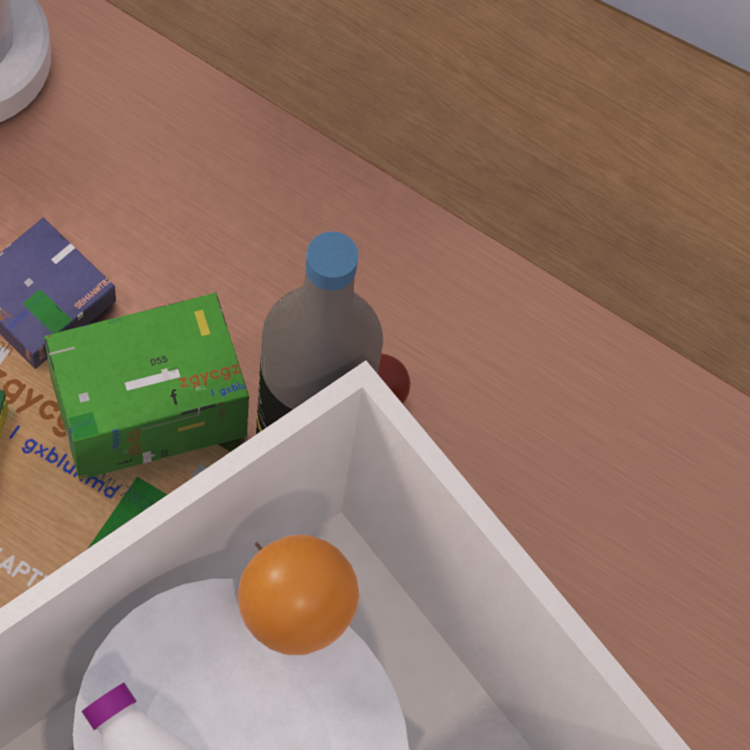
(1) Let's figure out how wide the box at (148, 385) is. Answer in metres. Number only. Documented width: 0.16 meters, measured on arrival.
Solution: 0.16
